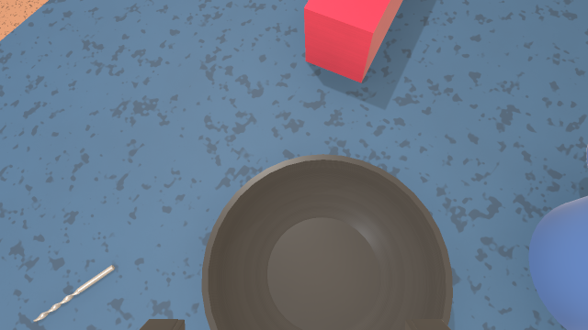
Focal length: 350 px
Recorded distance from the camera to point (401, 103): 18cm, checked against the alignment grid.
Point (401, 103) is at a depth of 18cm.
